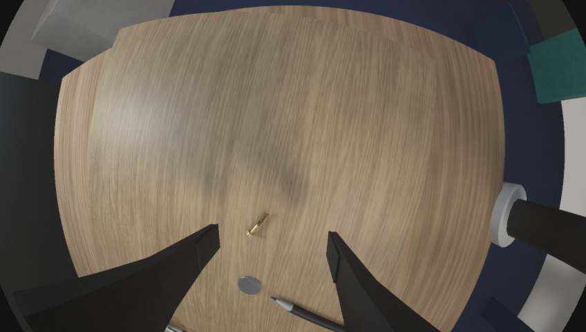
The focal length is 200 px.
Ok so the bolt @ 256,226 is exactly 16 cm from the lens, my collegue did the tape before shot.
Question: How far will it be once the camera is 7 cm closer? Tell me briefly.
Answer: That would be 9 cm.

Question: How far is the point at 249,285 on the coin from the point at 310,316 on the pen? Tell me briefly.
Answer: It comes to 7 cm.

